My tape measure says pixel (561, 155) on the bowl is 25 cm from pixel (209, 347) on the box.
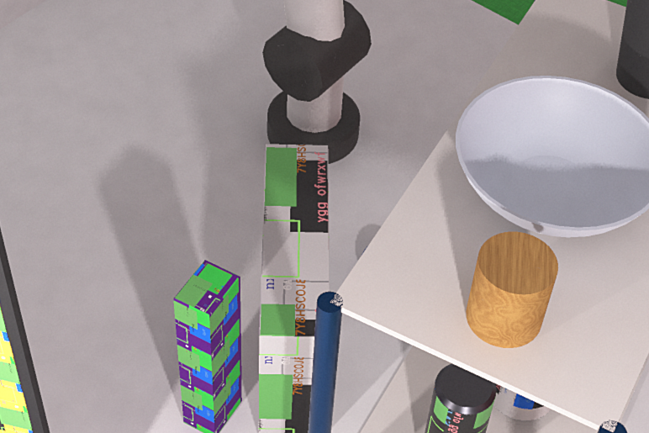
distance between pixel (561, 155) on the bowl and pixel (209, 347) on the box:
25 cm
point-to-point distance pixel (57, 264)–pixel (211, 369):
22 cm
